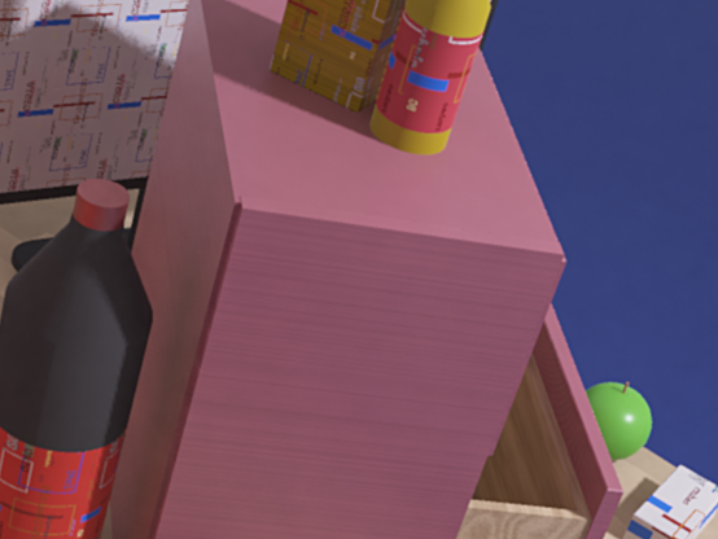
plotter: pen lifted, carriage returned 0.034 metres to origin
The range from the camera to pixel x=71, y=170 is 1.439 metres.
